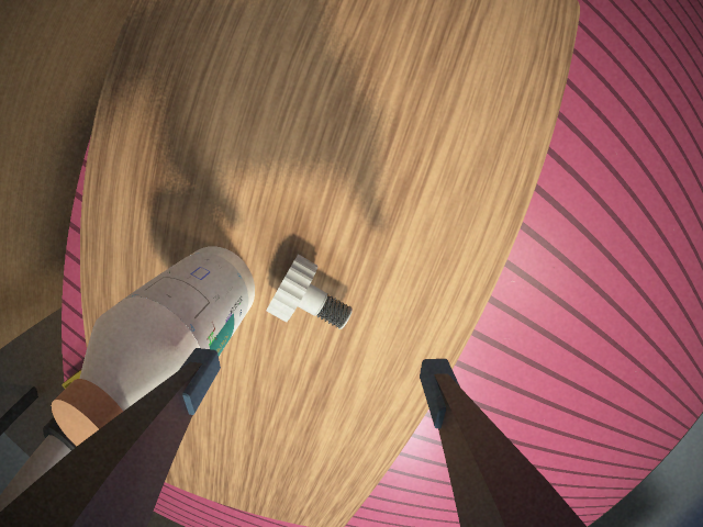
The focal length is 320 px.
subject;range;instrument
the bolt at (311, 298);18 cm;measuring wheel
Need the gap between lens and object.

18 cm

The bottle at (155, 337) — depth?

10.4 cm

